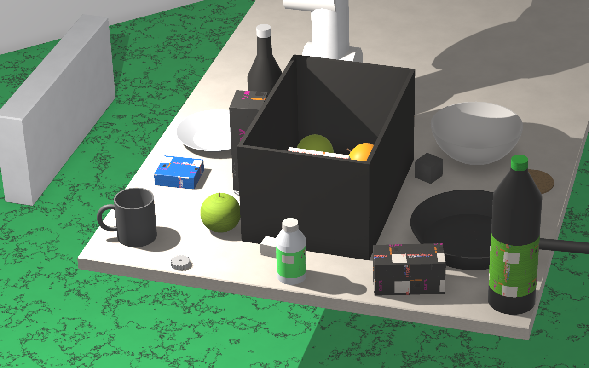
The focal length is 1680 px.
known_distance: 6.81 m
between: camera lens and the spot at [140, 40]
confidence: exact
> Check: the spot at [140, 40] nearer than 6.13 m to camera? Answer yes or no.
no
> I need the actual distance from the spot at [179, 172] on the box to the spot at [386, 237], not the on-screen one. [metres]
It comes to 0.56 m.
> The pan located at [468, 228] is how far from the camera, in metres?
The depth is 3.98 m.
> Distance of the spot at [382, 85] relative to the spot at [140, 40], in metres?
2.81 m
